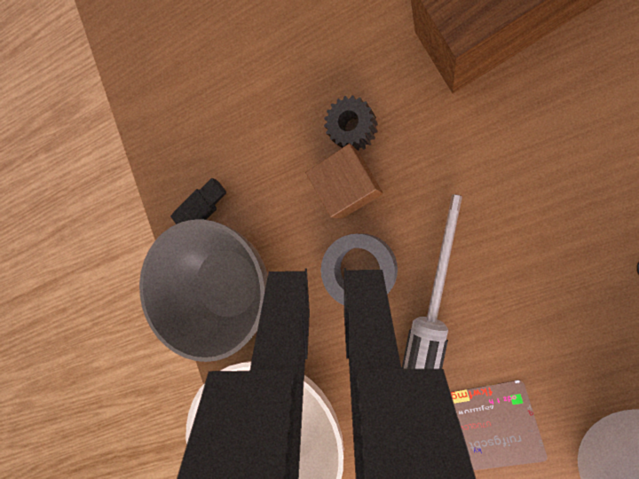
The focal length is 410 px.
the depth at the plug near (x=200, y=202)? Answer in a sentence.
The camera sees the plug near (x=200, y=202) at a depth of 32 cm.
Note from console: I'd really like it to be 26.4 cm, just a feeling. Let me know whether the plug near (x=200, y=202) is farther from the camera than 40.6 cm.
no
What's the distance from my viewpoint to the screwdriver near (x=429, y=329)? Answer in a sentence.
The depth of the screwdriver near (x=429, y=329) is 26.1 cm.
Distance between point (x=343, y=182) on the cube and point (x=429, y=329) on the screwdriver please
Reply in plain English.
Straight-line distance, point (x=343, y=182) on the cube to point (x=429, y=329) on the screwdriver: 10.9 cm.
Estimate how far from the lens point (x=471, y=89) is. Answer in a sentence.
Point (x=471, y=89) is at a depth of 27.2 cm.
